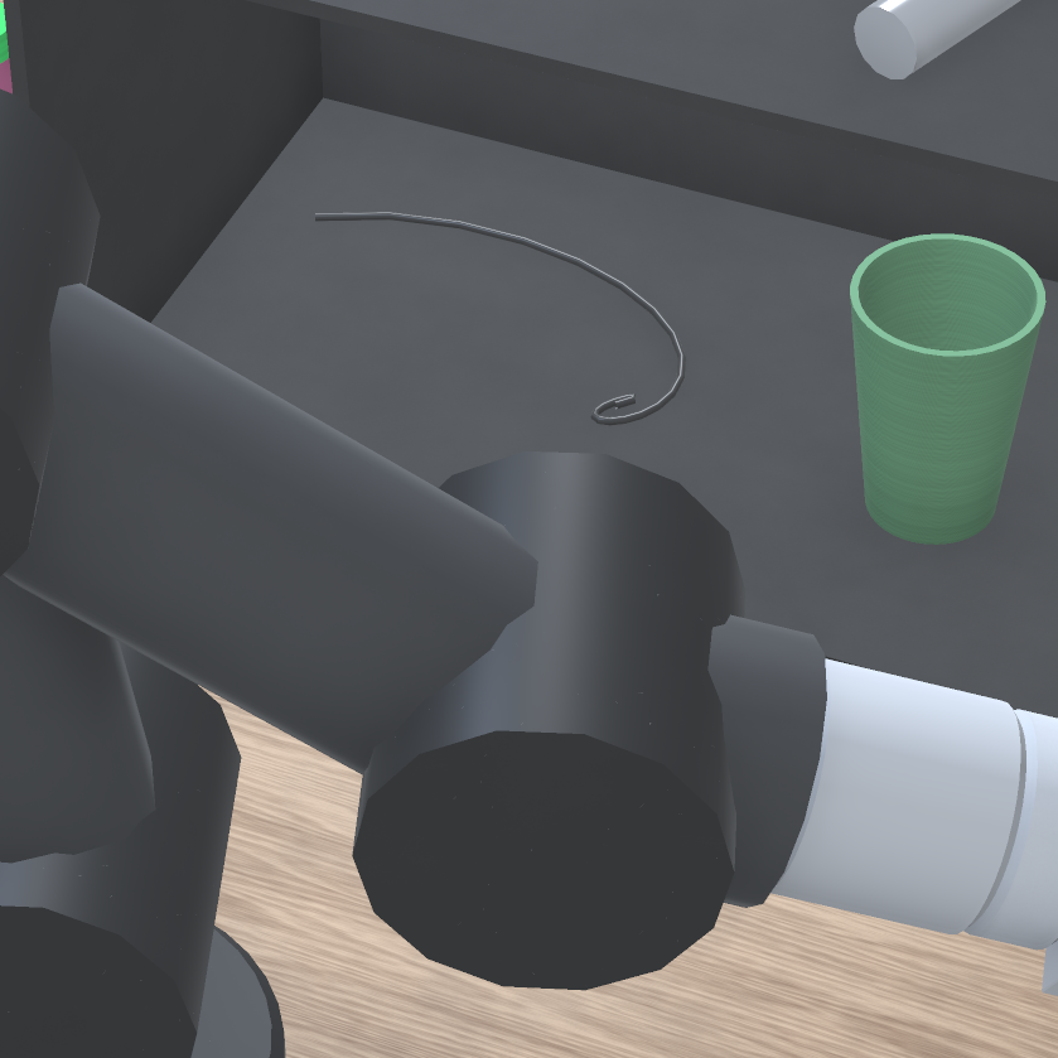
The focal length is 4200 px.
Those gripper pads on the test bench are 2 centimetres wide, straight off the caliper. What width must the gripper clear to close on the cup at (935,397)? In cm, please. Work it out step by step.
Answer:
Distance from the camera ~ 153.7 cm
Opposite edges: (855, 368), (1019, 407)
Span in the image = sqrt((1019 - 855)**2 + (407 - 368)**2) = 169 px
Real span = distance from the camera * span in the image / focal length = 153.7 * 169 / 4200 = 6.2 cm
